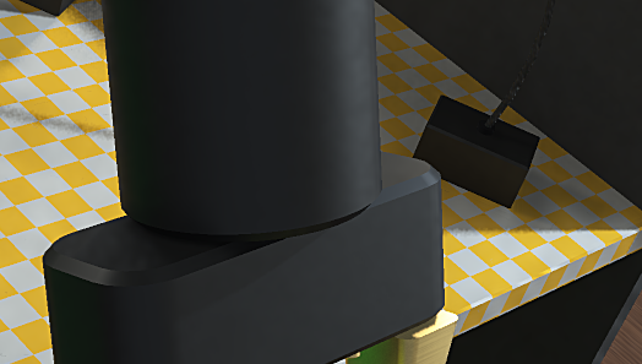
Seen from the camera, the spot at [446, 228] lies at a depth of 119.7cm.
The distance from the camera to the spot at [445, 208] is 121.8cm.
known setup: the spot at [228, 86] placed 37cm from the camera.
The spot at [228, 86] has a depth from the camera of 37cm.
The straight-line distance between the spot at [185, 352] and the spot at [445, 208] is 84.2cm.
